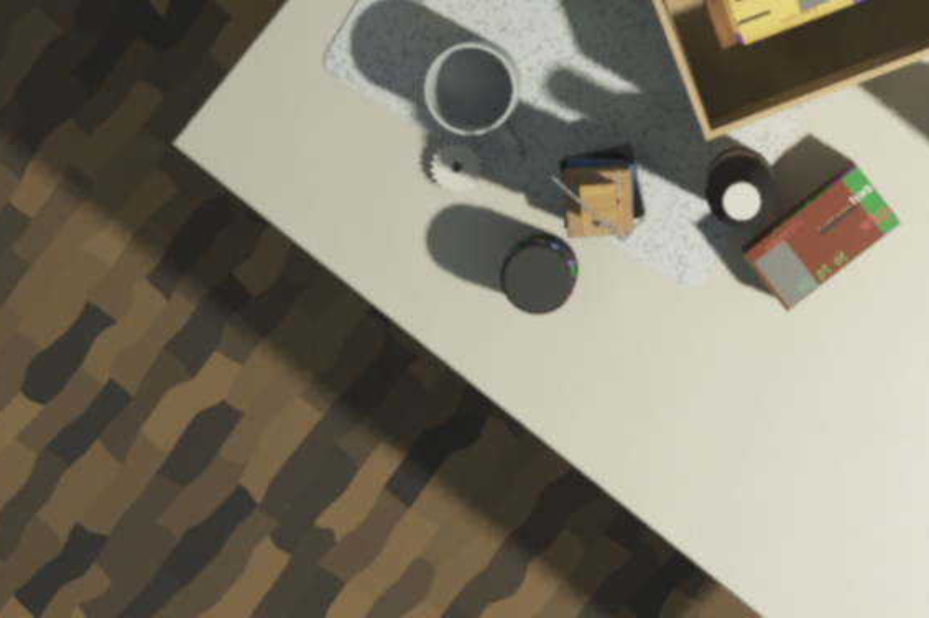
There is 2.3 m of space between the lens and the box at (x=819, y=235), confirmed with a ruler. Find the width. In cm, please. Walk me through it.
Distance ≈ 230.0 cm (as stated)
Opposite edges: (795, 205), (844, 267)
Span in pixels = √((844 − 795)² + (267 − 205)²) = 79 px
Focal length ≈ 3630 px
Actual span = distance × span in pixels / focal length = 230.0 × 79 / 3630 = 5.0 cm
